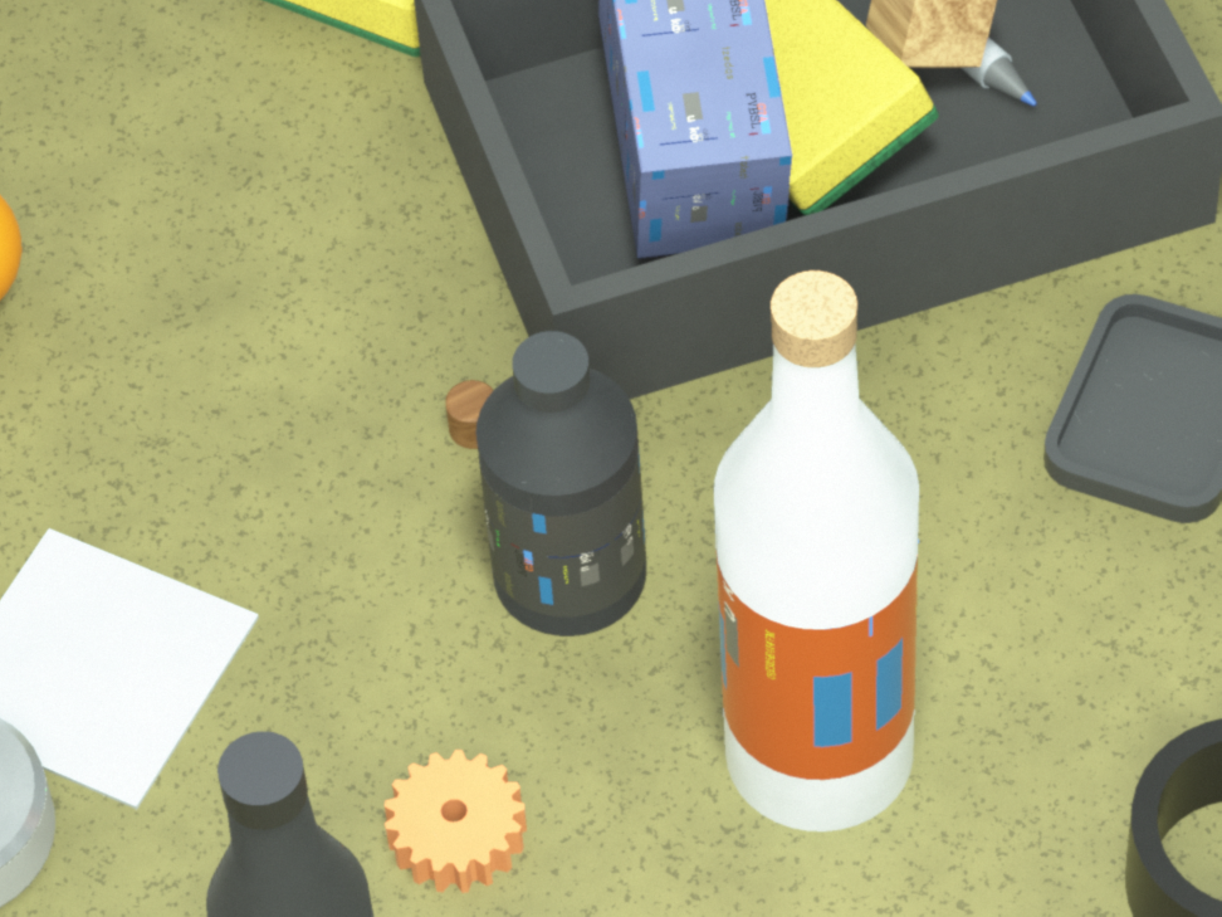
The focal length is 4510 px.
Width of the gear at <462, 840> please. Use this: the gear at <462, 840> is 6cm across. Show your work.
Actual span = 6.0 cm, as given
No estimate is needed, so the answer is 6.0 cm.
